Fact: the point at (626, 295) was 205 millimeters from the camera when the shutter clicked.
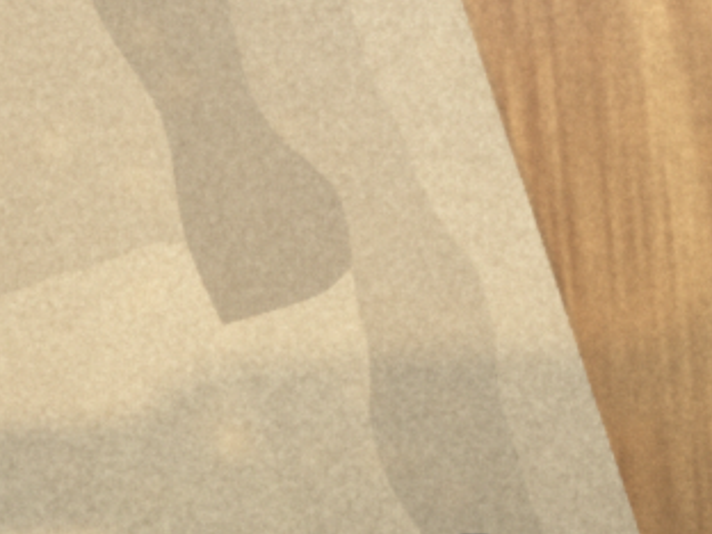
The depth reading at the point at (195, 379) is 189 millimeters.
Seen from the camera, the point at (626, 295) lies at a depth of 205 millimeters.
